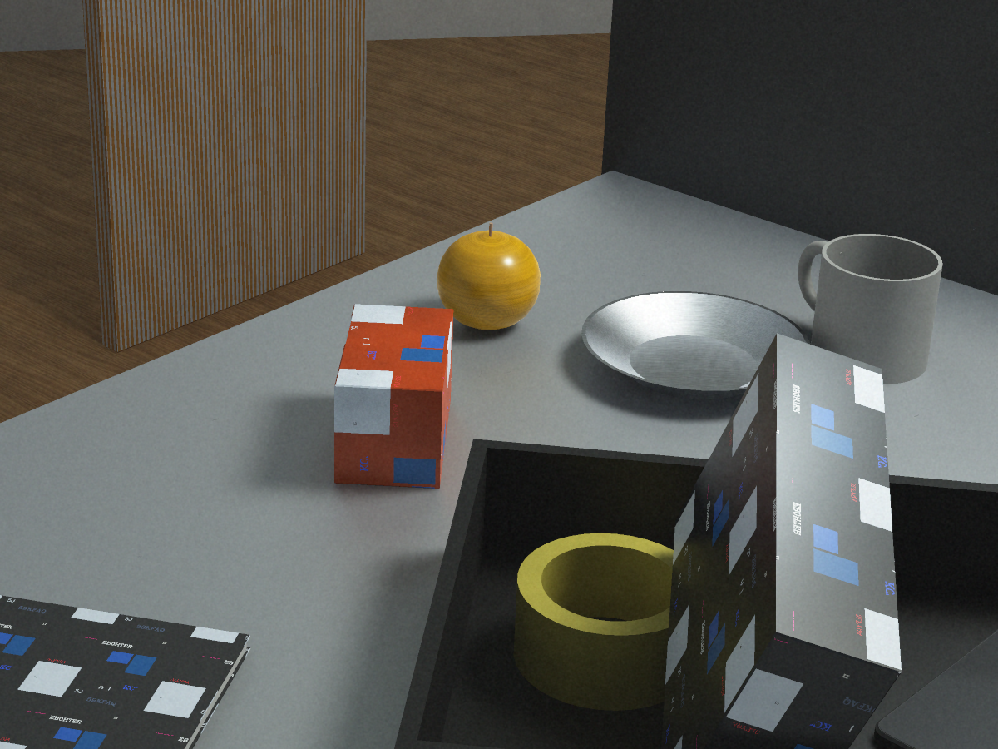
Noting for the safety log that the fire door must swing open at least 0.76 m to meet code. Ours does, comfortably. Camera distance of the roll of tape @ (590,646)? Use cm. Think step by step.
True size ≈ 8.4 cm
Edges: (515, 616), (668, 625)
Size in the image = √((668 − 515)² + (625 − 616)²) = 153 px
Focal length ≈ 1980 px
Distance = focal length × true size ÷ size in the image = 1980 × 8.4 ÷ 153 = 108.7 cm
